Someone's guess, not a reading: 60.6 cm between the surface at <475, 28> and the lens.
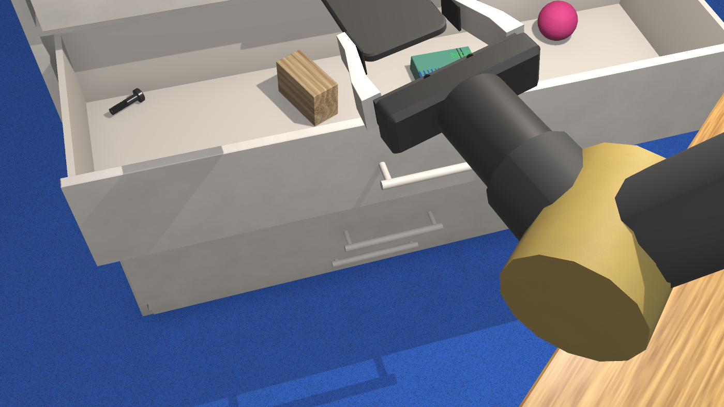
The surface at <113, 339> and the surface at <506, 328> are 71.7 cm apart.
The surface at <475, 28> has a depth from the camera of 57.7 cm.
